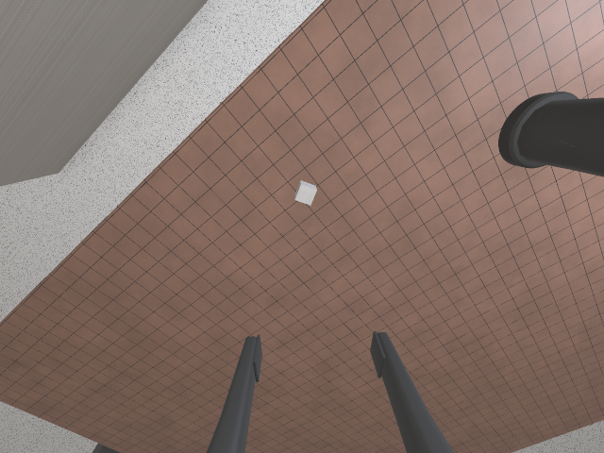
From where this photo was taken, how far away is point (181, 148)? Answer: 12.1 in
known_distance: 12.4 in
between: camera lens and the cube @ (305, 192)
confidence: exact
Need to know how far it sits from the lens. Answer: 12.4 in
